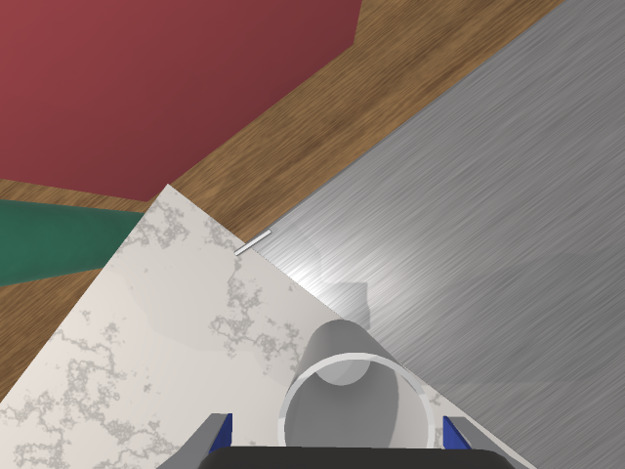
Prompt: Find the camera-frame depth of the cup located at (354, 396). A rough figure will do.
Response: ~0.27 metres

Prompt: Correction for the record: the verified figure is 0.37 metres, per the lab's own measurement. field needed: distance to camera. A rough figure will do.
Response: 0.37 metres

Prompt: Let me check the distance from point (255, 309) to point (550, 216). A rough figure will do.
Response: ~0.31 metres

